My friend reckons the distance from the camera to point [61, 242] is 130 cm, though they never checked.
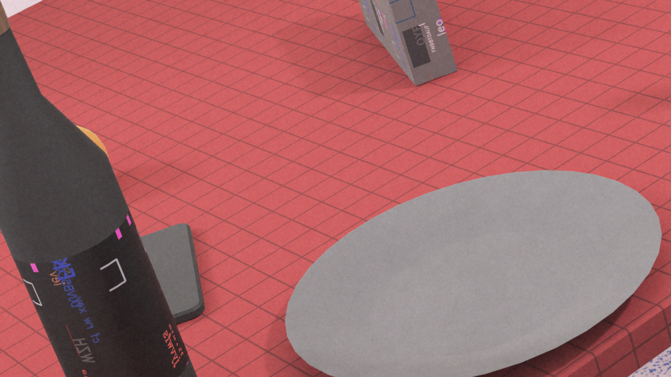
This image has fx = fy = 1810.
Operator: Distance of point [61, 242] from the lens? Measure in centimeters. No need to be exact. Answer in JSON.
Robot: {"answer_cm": 106}
